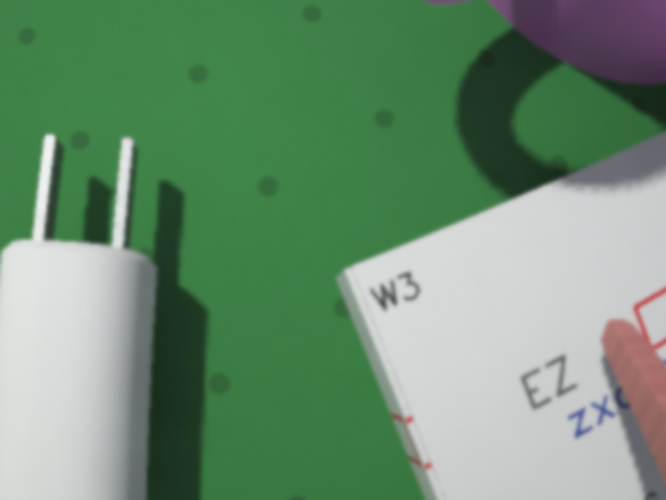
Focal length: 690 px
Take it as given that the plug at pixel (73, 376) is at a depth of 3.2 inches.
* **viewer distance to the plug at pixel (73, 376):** 3.2 inches.
